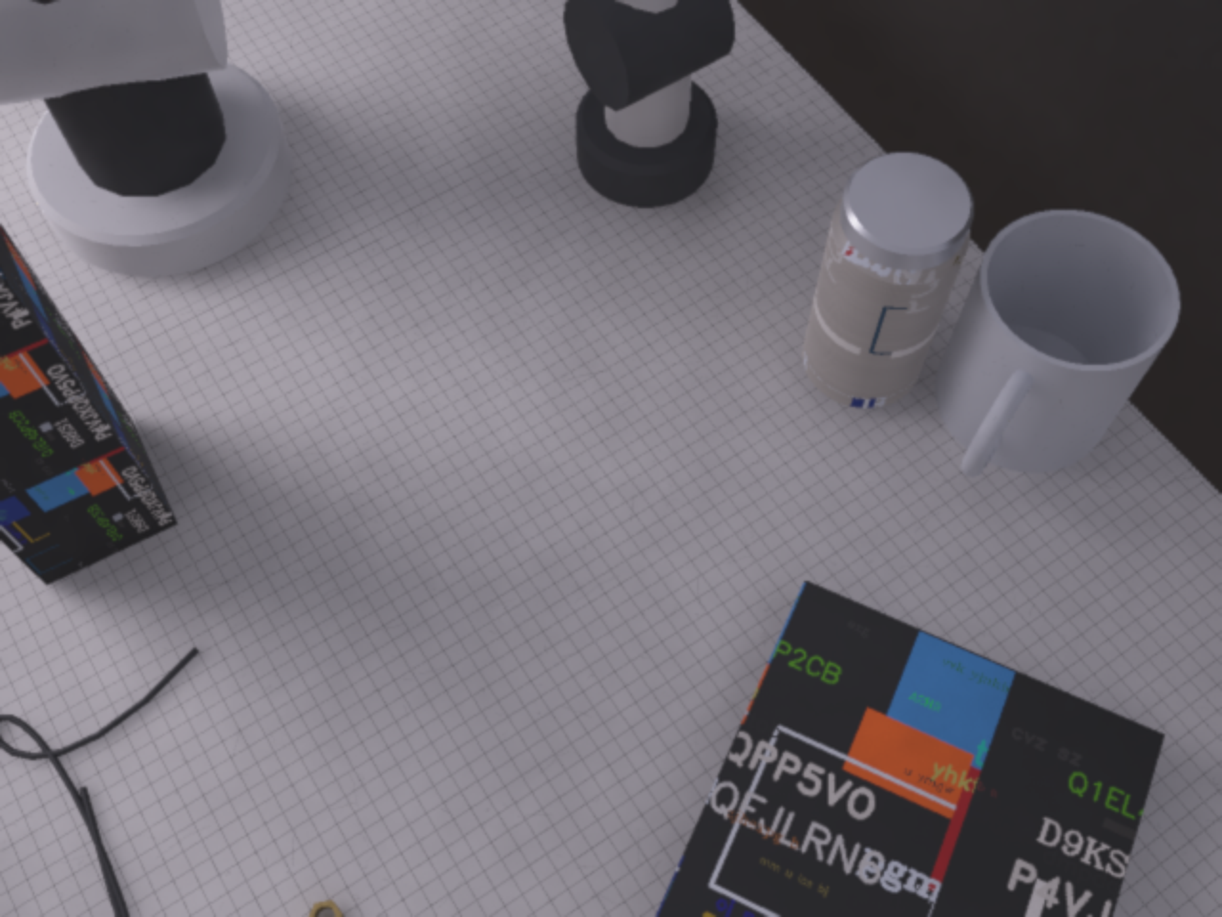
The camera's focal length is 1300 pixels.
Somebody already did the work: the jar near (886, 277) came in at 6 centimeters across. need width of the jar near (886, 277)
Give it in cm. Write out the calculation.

Physical size ≈ 6.0 cm (from the question)
There's nothing to calculate: the width is 6.0 cm.
